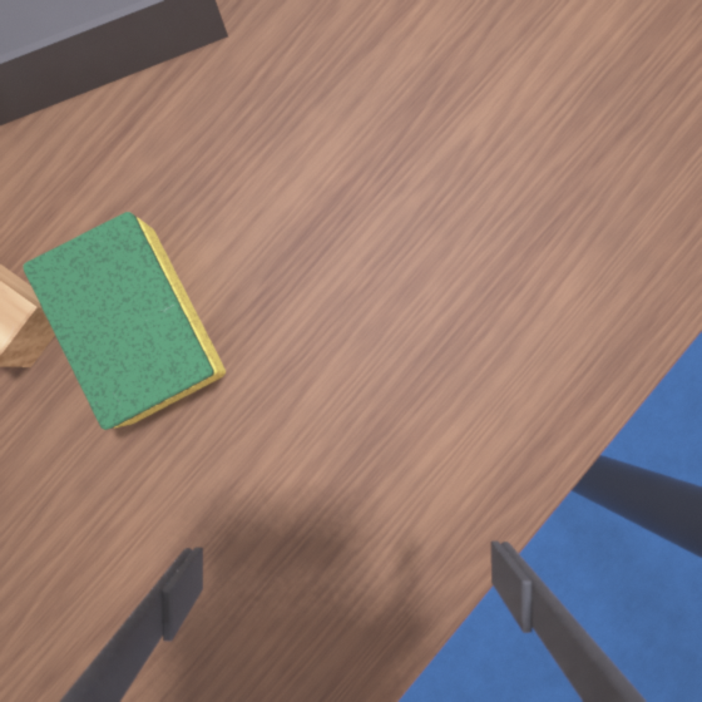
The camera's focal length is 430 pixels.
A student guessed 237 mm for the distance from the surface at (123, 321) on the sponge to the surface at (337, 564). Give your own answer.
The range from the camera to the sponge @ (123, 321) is 214 mm.
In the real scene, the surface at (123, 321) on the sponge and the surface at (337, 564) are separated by 171 mm, point to point.
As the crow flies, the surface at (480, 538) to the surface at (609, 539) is 1160 mm.
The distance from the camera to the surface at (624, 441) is 1149 mm.
